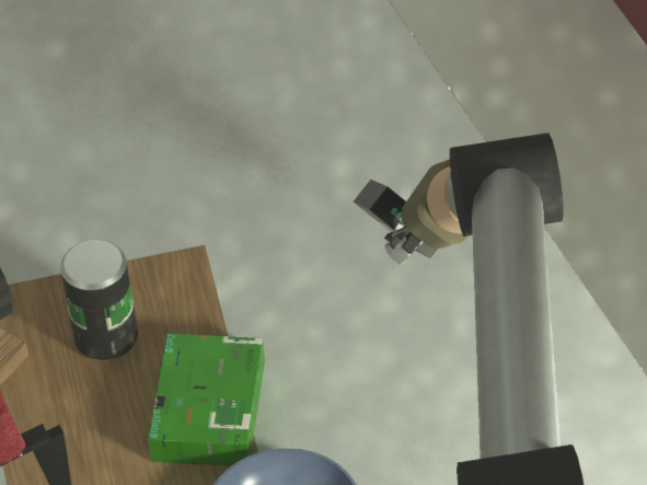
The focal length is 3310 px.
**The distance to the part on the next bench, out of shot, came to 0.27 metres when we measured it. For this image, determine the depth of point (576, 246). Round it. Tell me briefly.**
Roughly 4.6 metres.

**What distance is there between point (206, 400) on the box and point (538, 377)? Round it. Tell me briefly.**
Straight line: 0.7 metres.

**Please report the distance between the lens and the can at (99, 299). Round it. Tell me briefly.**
Depth: 3.3 metres.

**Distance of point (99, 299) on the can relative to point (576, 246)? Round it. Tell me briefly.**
My estimate is 1.4 metres.

